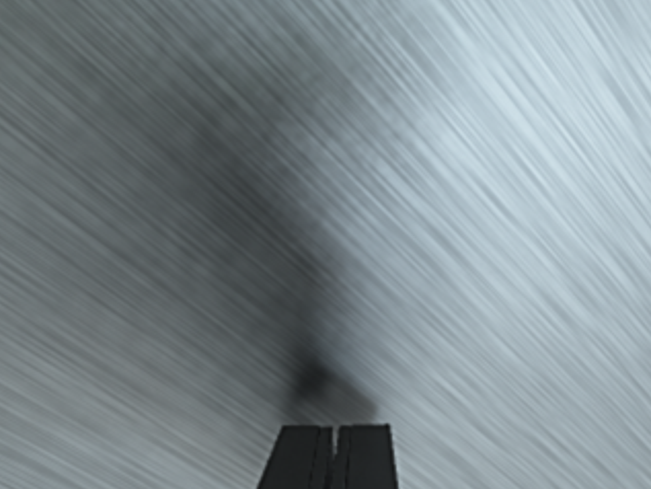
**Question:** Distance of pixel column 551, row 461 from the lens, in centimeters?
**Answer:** 14.8 centimeters, roughly.

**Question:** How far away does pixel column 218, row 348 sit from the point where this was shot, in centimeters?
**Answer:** It's roughly 12.3 centimeters from the lens.

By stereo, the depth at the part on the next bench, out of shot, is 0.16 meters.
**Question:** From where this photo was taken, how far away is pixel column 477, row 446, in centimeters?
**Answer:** Roughly 14.3 centimeters.

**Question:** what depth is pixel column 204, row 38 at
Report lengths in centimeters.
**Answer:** Approximately 9.5 centimeters.

